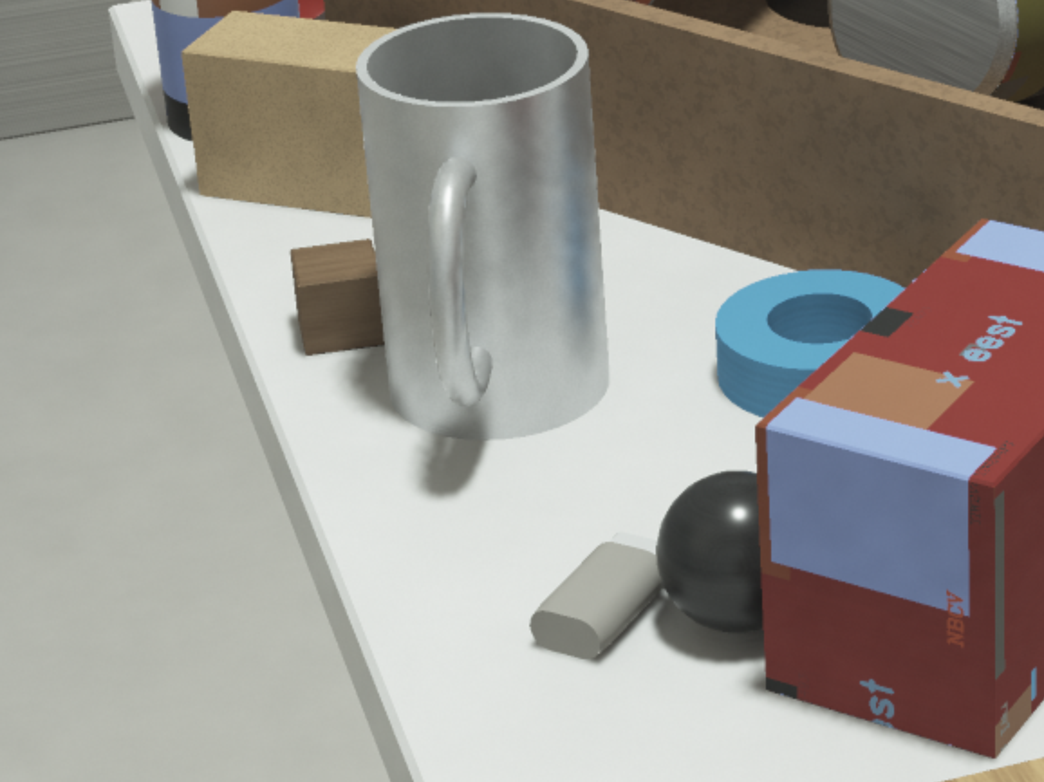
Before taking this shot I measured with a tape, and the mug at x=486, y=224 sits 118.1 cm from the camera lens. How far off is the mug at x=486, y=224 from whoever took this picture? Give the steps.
Depth = 118.1 cm (given)
So the depth is 118.1 cm.
